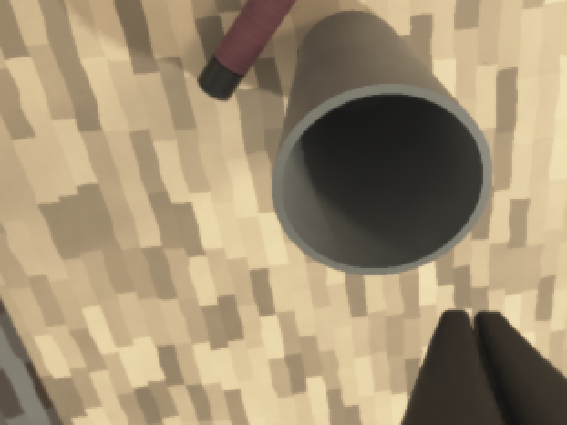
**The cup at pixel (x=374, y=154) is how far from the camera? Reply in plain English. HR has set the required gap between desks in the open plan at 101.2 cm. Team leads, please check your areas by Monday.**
The depth of the cup at pixel (x=374, y=154) is 26.4 cm.

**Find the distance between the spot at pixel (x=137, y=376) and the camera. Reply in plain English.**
The spot at pixel (x=137, y=376) has a depth from the camera of 38.8 cm.

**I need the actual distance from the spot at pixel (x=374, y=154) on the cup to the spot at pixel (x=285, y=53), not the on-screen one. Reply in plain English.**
Taking depth into account, the spot at pixel (x=374, y=154) on the cup and the spot at pixel (x=285, y=53) are 6 cm apart.

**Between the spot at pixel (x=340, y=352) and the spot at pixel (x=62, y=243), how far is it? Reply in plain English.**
Going straight from the spot at pixel (x=62, y=243) to the spot at pixel (x=340, y=352) covers 16.1 cm.

